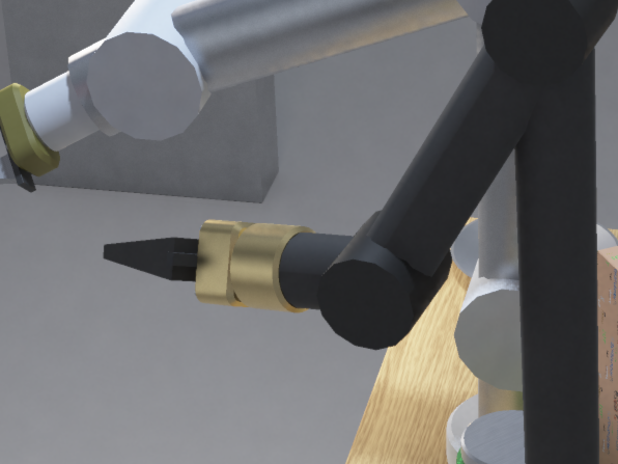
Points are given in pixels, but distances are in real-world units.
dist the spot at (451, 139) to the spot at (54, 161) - 0.55m
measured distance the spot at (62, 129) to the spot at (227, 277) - 0.37m
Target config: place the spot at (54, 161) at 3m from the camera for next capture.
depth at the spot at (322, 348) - 3.62m
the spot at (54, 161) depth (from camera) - 1.77m
